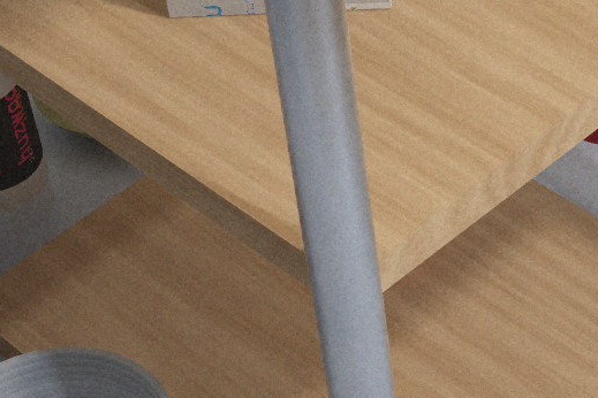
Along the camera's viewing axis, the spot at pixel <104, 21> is 74.8 centimetres out.
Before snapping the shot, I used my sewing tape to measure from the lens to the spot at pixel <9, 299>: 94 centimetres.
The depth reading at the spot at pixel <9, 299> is 94 centimetres.
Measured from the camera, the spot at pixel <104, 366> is 78.2 centimetres away.
